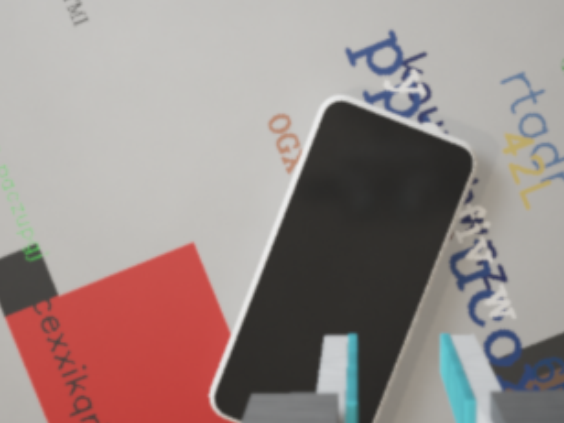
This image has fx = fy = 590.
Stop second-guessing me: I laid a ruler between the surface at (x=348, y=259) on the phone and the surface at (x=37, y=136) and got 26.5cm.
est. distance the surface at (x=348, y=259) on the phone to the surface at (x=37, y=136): 26.5cm
